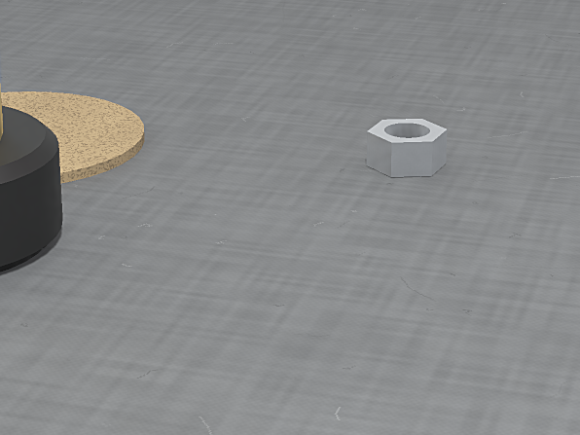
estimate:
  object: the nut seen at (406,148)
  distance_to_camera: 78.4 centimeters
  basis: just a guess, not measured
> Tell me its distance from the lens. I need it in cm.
62.5 cm from the camera.
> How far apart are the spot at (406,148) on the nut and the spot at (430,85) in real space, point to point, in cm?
It's about 11.2 cm.
